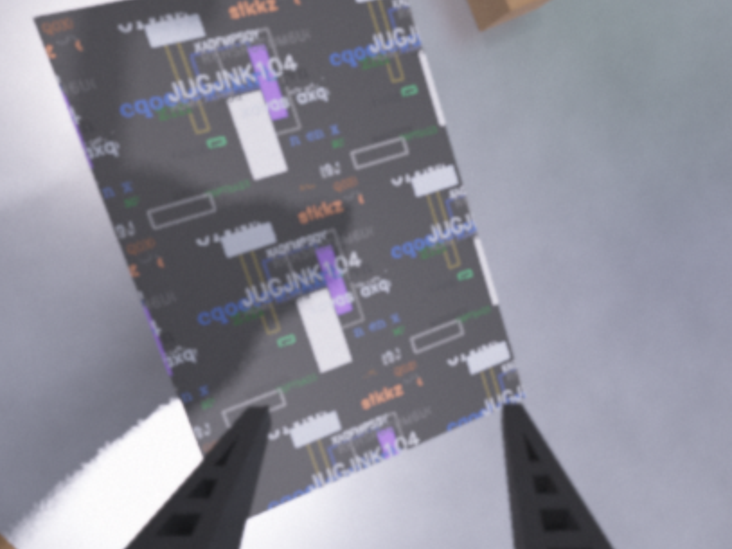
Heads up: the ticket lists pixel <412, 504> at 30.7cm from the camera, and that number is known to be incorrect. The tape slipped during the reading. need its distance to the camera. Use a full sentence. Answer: Pixel <412, 504> is at a depth of 28.8cm.
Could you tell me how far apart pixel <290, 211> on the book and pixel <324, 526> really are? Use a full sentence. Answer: The distance from pixel <290, 211> on the book to pixel <324, 526> is 12.2cm.
